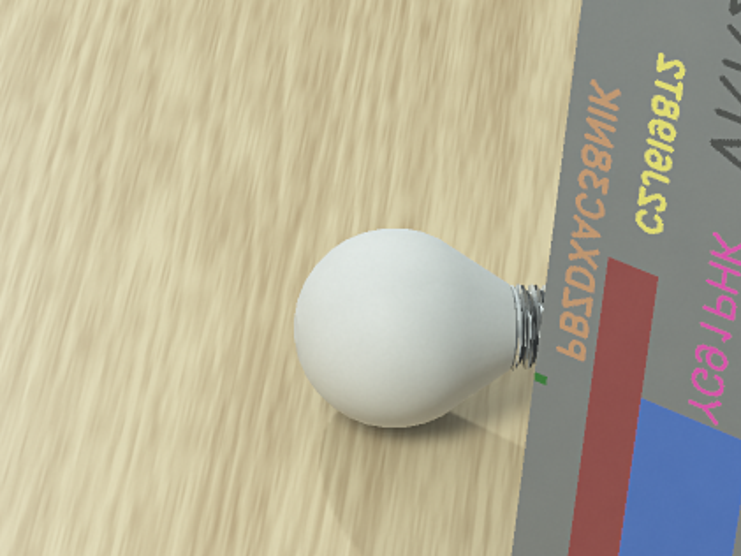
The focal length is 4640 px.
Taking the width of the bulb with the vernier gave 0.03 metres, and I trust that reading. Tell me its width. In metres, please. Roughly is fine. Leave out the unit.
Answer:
0.03
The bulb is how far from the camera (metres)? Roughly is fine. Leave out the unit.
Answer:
0.63
